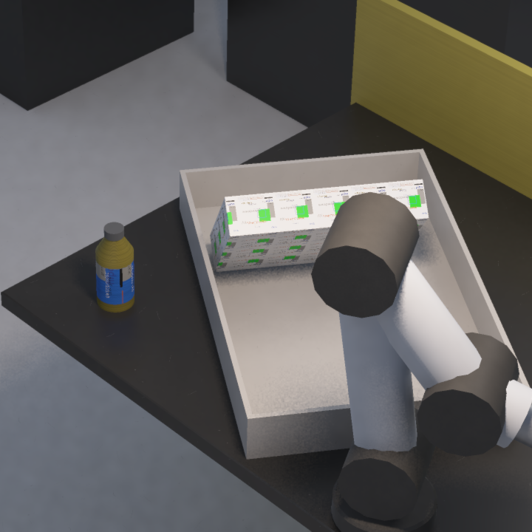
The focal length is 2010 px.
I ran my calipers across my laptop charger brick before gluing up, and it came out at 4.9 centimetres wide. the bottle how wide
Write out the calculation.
Depth ~ 299.3 cm
Edge pixels: (96, 267), (133, 266)
Size in pixels = sqrt((133 - 96)**2 + (267 - 266)**2) = 37 px
True size = depth * size in pixels / focal length = 299.3 * 37 / 2010 = 5.5 cm
